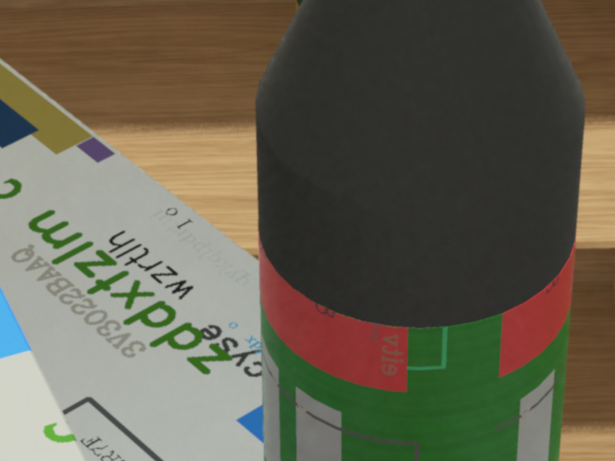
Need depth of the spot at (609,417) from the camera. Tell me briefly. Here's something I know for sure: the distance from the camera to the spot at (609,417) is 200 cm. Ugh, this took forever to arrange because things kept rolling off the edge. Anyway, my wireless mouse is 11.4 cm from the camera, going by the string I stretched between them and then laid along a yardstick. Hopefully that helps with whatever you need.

Seen from the camera, the spot at (609,417) lies at a depth of 200 cm.

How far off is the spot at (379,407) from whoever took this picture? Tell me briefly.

The distance between the lens and the spot at (379,407) is 61.4 cm.

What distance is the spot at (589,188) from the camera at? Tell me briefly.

The camera sees the spot at (589,188) at a depth of 176.5 cm.

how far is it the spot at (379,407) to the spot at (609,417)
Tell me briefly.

The 3D distance between the spot at (379,407) and the spot at (609,417) comes to 140.6 cm.

